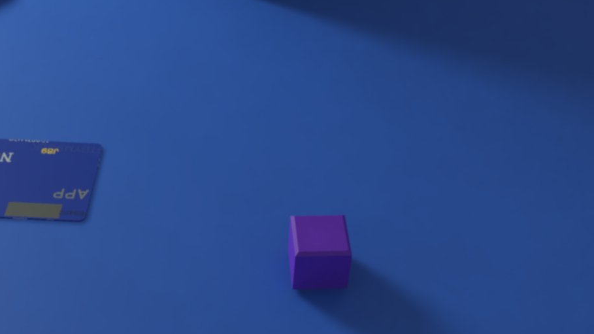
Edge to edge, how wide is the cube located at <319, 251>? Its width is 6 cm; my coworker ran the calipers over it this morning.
6 cm

